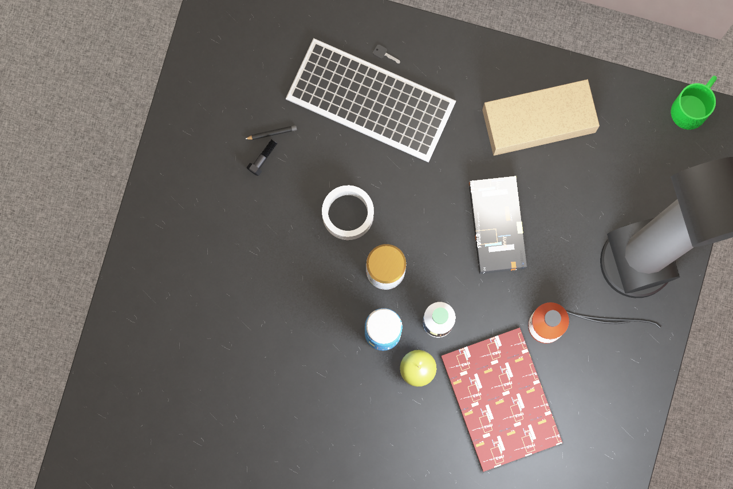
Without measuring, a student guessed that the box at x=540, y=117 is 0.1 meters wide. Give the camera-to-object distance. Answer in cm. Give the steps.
Real span ≈ 10.2 cm
Edge pixels: (534, 91), (546, 143)
Span in the image = √((546 − 534)² + (143 − 91)²) = 53 px
Focal length ≈ 2070 px
Distance = focal length × real span ÷ span in the image = 2070 × 10.2 ÷ 53 = 398.4 cm
